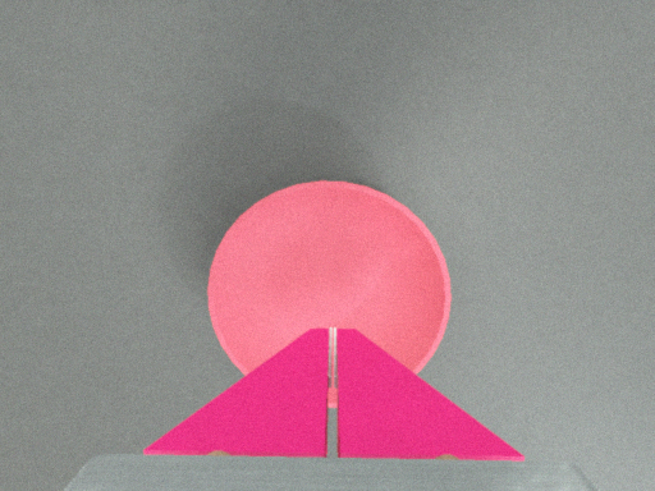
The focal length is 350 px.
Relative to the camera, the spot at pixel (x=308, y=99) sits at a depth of 0.193 m.
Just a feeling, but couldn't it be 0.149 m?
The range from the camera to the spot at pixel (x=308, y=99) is 0.193 m.
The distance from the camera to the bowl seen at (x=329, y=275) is 0.213 m.
